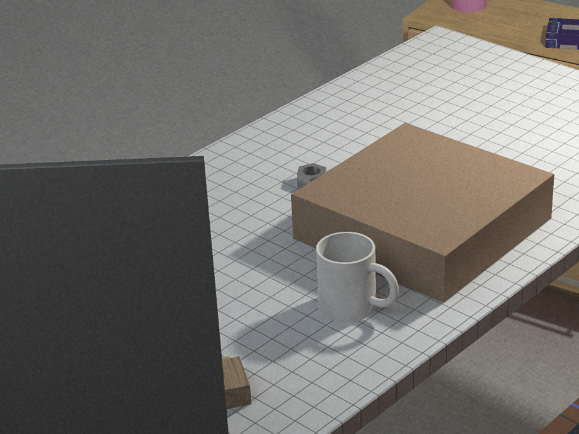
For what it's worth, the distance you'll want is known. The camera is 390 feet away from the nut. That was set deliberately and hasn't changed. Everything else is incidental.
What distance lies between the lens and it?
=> It looks closer to 6.4 feet, so I'd double-check that 390 feet.
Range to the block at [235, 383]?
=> Approximately 5 feet.
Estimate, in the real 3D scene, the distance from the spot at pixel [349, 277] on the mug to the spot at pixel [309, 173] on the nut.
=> Approximately 1.1 feet.
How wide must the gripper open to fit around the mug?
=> Approximately 0.3 feet.
